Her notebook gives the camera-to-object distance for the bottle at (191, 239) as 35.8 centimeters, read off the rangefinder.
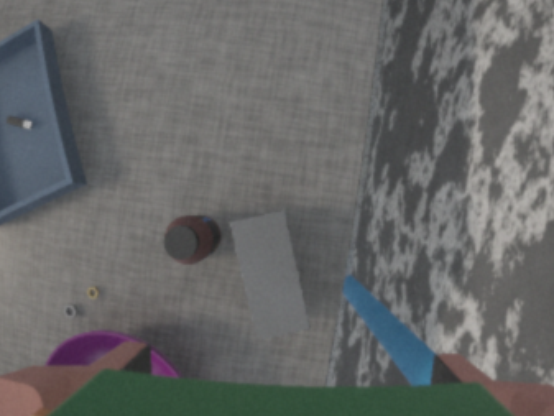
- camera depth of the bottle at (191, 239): 35.8 centimeters.
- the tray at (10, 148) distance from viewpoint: 45.2 centimeters.
